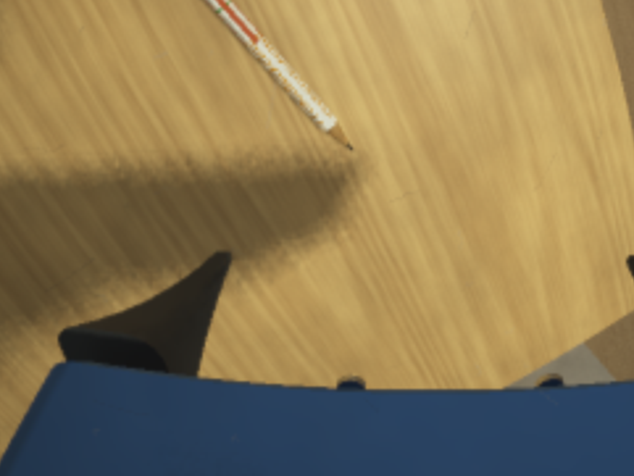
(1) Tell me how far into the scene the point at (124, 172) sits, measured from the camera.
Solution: 24.1 cm
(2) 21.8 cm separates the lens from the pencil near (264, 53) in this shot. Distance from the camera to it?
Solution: 21.8 cm
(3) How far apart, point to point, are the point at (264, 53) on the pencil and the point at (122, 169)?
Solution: 8.3 cm
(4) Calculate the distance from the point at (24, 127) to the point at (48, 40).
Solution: 4.1 cm
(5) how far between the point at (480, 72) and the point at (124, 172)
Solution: 16.8 cm
